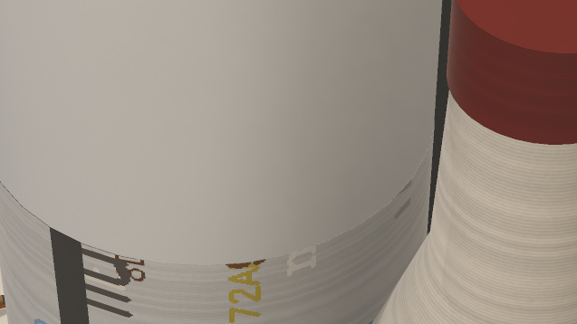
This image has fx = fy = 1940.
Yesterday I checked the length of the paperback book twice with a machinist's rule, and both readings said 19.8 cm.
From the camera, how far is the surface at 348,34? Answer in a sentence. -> The camera is 31.9 cm from the surface at 348,34.
